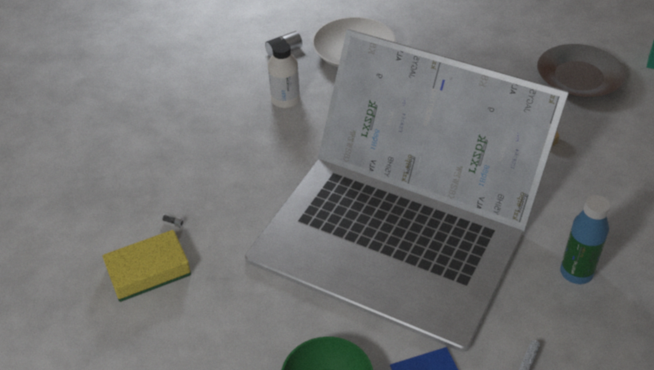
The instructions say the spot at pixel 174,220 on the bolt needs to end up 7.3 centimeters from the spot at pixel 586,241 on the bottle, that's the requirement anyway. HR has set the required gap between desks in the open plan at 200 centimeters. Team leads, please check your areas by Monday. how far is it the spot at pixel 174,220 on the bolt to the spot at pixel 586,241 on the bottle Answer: About 58 centimeters
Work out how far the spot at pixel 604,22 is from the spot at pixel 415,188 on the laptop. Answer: About 59.4 centimeters
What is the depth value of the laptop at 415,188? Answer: About 121.7 centimeters
